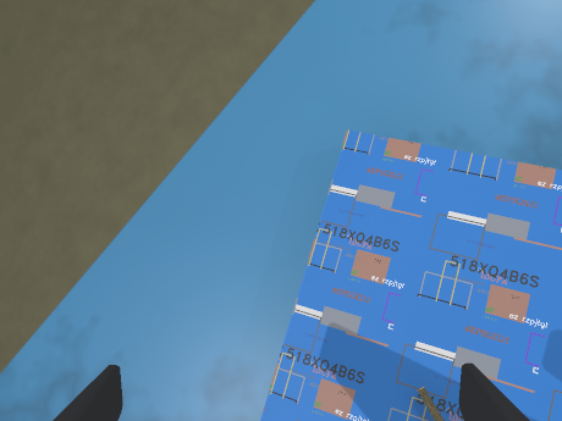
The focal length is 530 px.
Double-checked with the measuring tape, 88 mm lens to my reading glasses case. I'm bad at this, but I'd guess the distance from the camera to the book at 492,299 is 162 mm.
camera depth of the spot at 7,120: 1454 mm.
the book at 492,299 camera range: 222 mm.
